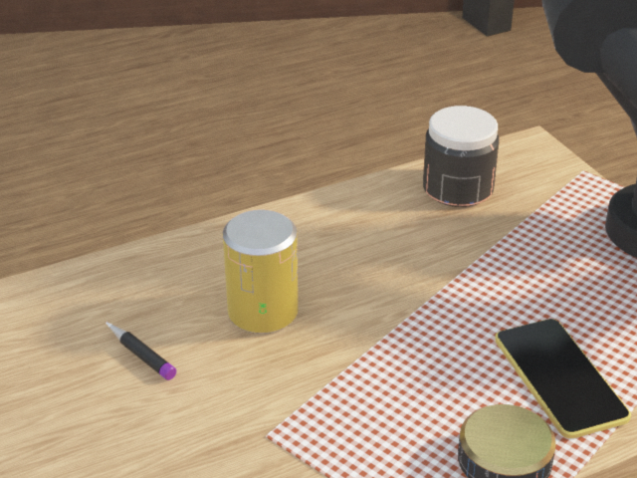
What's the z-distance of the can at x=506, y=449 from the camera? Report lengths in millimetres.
1007
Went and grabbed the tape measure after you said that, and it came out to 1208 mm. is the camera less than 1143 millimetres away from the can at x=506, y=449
no
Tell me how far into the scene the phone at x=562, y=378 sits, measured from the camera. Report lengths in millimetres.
1338
